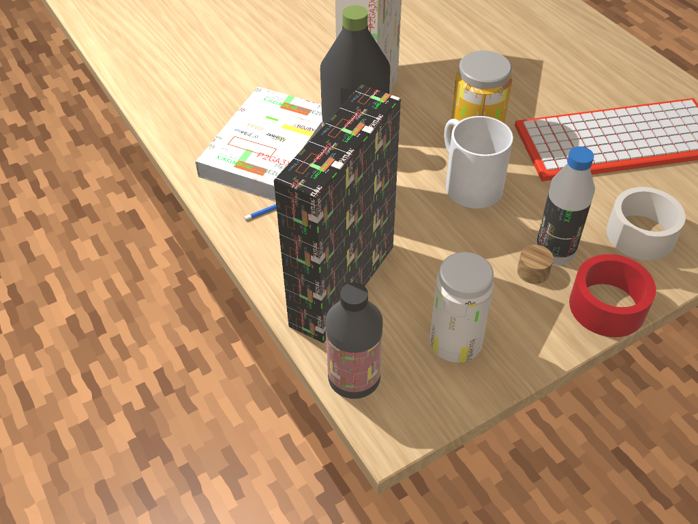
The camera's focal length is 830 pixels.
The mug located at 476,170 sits 1.147 metres from the camera.
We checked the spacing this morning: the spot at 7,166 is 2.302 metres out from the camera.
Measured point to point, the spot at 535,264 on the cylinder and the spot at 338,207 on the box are 0.318 metres apart.
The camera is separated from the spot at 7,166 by 2.302 metres.
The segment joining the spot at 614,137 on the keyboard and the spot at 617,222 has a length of 0.208 metres.
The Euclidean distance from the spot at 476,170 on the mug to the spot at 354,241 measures 0.243 metres.
